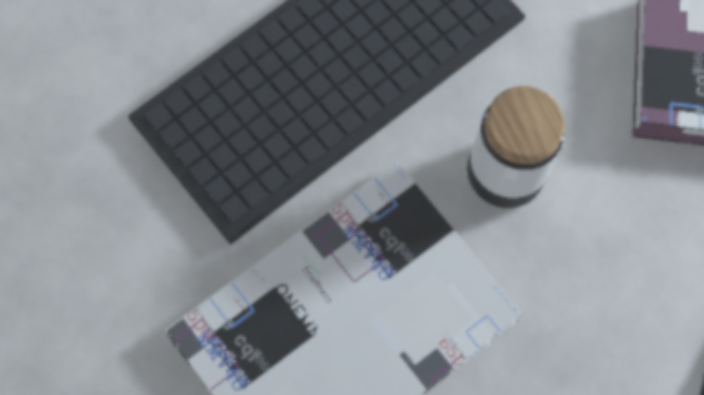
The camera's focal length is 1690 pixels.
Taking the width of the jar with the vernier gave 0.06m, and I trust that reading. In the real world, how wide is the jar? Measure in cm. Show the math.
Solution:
True size = 6.0 cm (your figure)
No estimate is needed, so the answer is 6.0 cm.
